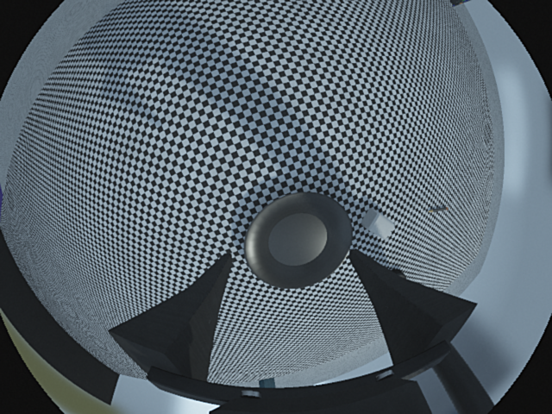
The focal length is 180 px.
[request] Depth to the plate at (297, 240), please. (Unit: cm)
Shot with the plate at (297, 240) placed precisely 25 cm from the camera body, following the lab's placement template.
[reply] 25 cm
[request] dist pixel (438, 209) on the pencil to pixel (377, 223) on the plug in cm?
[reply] about 19.9 cm
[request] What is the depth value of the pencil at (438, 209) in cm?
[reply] about 27.6 cm
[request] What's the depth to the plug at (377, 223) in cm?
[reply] about 23.3 cm
